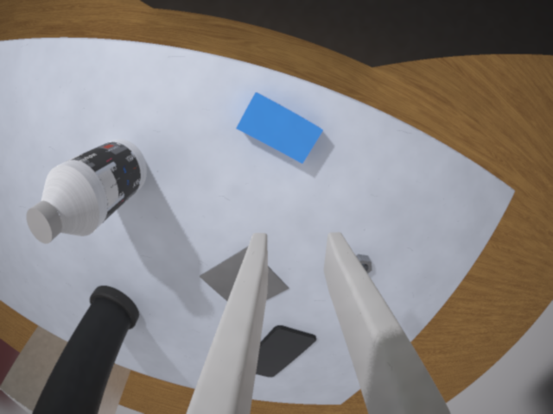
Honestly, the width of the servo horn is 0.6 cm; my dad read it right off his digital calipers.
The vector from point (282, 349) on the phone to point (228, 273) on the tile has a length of 18.2 cm.
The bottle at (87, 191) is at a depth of 16.4 cm.
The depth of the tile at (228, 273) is 32 cm.
